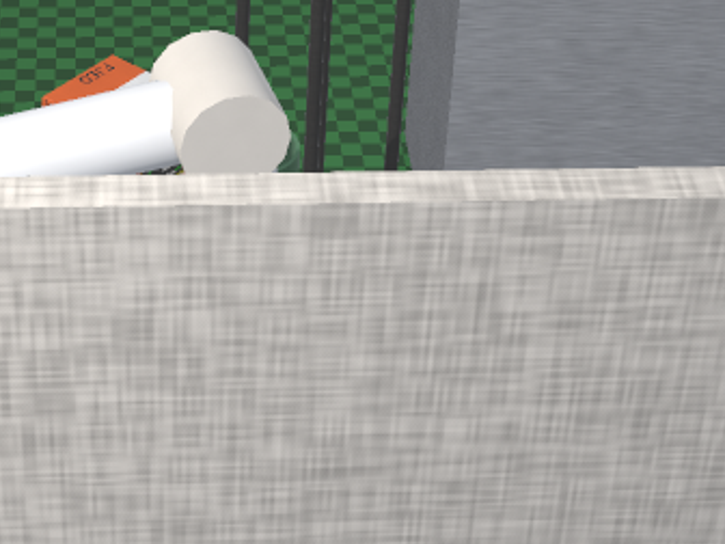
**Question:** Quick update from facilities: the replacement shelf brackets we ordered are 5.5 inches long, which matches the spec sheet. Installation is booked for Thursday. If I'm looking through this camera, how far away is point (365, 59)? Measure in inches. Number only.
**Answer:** 123.3

